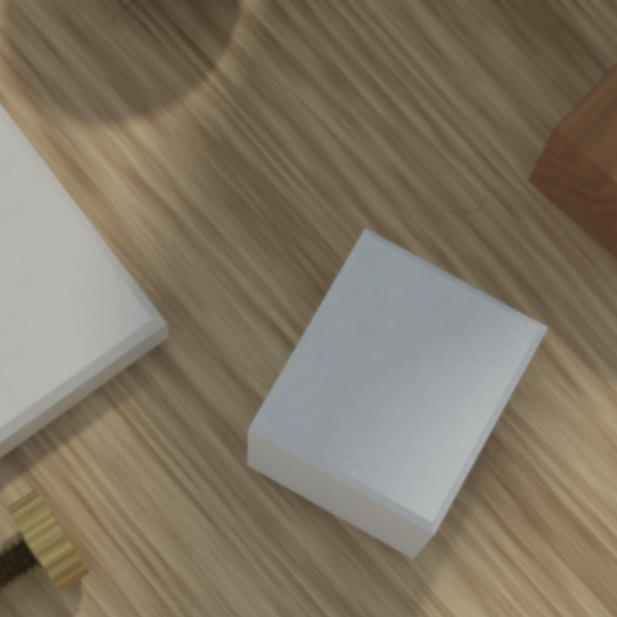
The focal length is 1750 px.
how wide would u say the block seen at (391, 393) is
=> 3.7 centimeters.
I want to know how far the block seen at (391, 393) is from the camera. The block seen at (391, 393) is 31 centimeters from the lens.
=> 31 centimeters.
